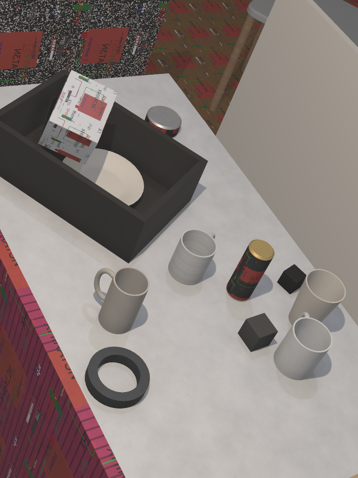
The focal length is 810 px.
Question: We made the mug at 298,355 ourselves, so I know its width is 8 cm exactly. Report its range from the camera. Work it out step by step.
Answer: True size = 8.0 cm (your figure)
Edge pixels: (285, 335), (319, 361)
Size in pixels = sqrt((319 - 285)^2 + (361 - 335)^2) = 43 px
Depth = focal length * true size / size in pixels = 810 * 8.0 / 43 = 150.7 cm
